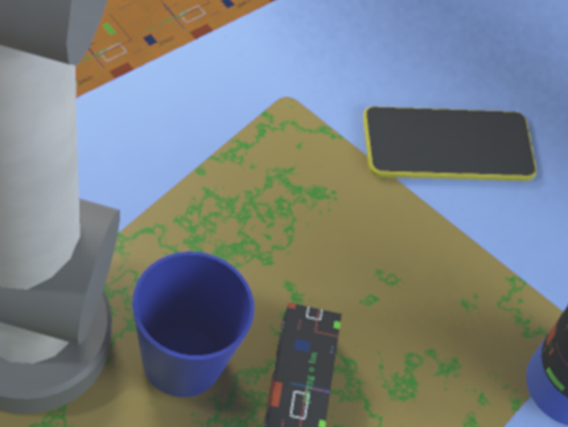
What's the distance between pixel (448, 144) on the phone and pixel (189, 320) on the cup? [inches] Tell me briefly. About 11.8 inches apart.
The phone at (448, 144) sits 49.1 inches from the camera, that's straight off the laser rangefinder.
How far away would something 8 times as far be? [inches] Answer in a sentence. That would be 392.8 inches.
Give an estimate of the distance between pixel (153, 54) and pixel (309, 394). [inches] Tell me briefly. Straight line: 57.7 inches.
